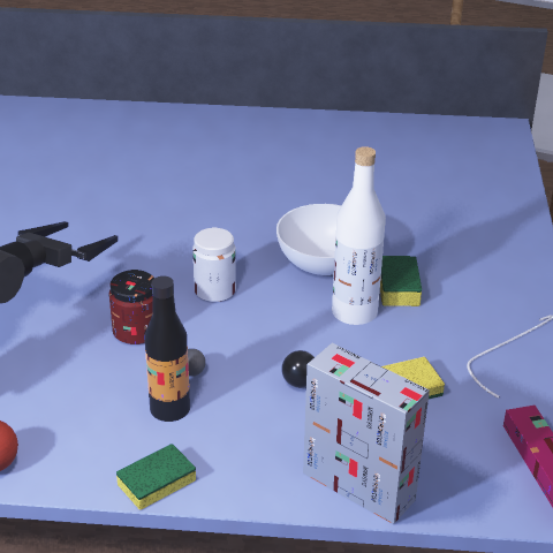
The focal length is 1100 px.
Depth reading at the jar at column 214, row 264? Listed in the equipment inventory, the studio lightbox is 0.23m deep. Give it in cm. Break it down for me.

Real span ≈ 6.8 cm
Edges: (194, 264), (235, 264)
Span in the image = 235 − 194 = 41 px
Distance = focal length × real span / span in the image = 1100 × 6.8 / 41 = 182.4 cm
